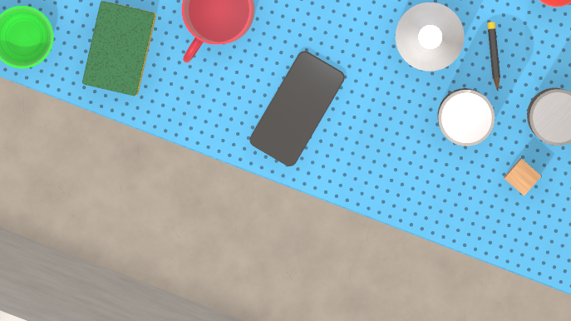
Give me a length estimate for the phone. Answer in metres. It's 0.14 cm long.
I think there's been a mix-up: it looks like 0.14 m, not 0.14 cm.
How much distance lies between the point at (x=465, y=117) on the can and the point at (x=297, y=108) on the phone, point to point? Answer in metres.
~0.25 m
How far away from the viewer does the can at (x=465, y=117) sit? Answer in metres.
~4.79 m
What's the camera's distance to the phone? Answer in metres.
~4.89 m
